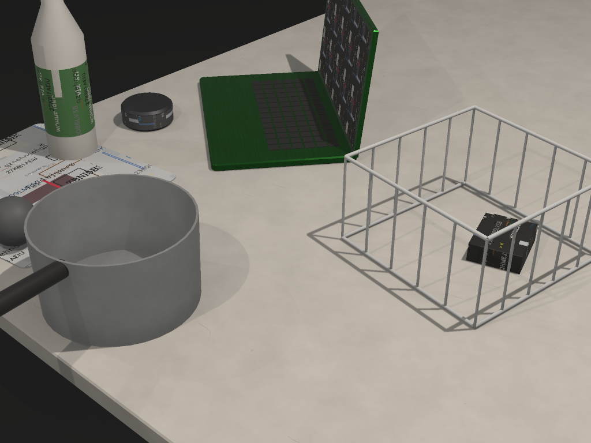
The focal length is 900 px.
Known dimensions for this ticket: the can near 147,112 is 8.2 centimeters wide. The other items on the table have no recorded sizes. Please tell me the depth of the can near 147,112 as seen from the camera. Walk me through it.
Physical size ≈ 8.2 cm (from the question)
Edges: (122, 114), (172, 109)
Apparent size = √((172 − 122)² + (114 − 109)²) = 50 px
Distance = focal length × physical size ÷ apparent size = 900 × 8.2 ÷ 50 = 147.6 cm
